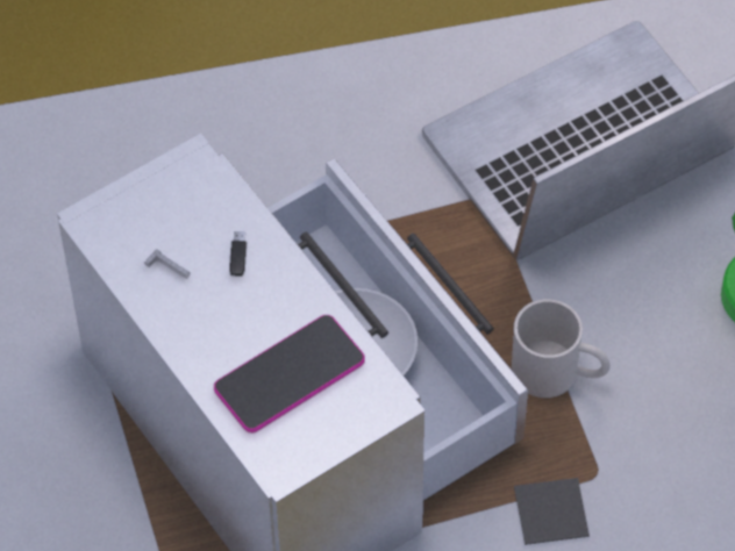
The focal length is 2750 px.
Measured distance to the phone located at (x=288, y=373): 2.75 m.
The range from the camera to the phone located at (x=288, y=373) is 2.75 m.
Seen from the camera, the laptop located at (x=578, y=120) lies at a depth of 3.24 m.
